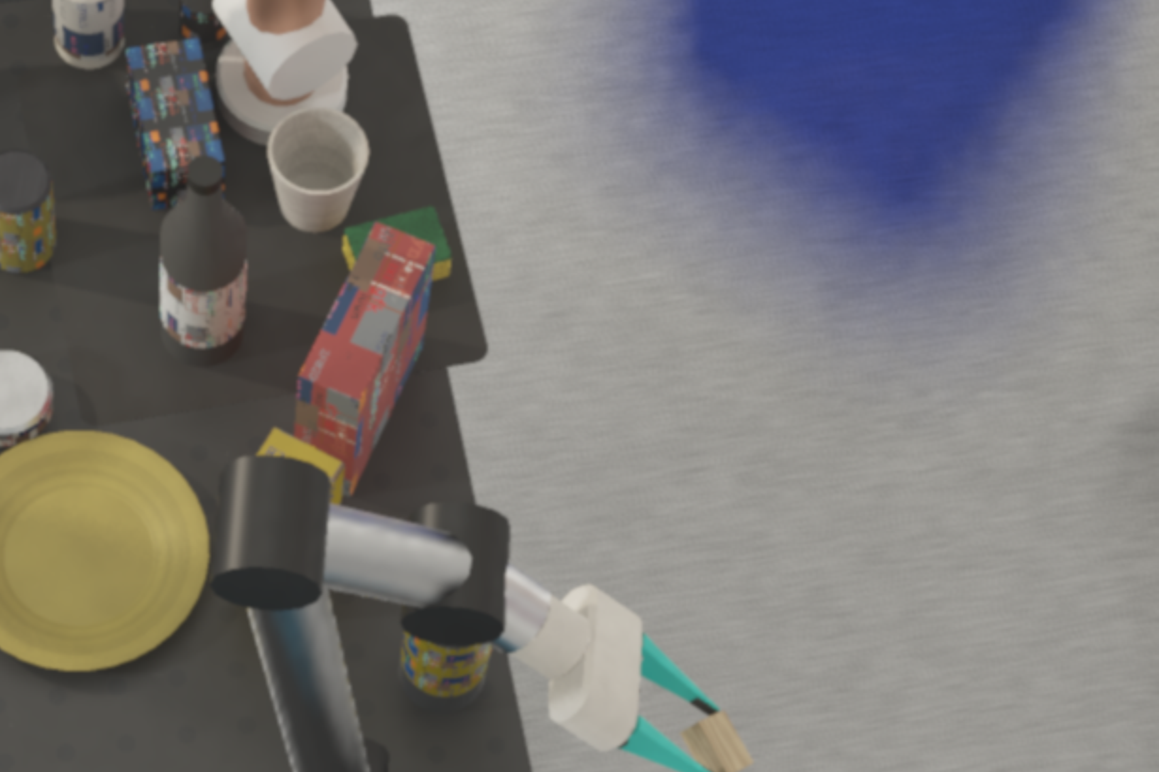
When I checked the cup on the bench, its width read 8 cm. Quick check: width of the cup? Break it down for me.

True span: about 8.0 cm, as given
There's nothing to calculate: the width is 8.0 cm.
